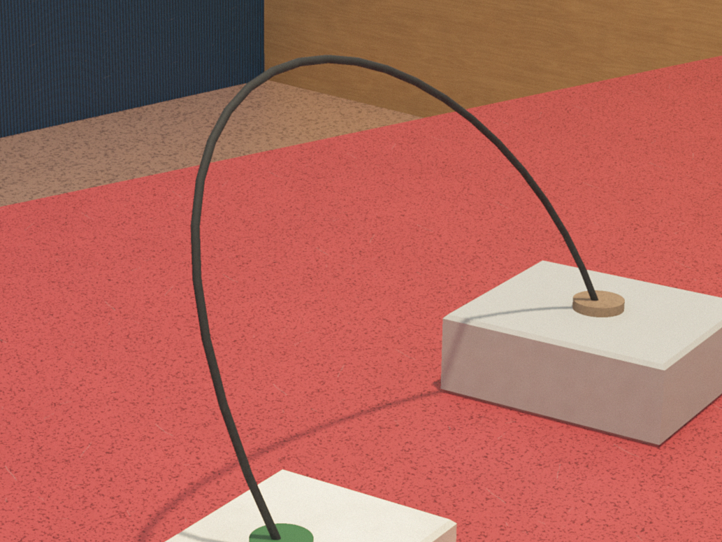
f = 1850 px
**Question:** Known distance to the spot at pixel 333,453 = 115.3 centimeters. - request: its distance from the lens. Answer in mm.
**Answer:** 1153 mm

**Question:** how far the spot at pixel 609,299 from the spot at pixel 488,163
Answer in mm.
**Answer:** 554 mm

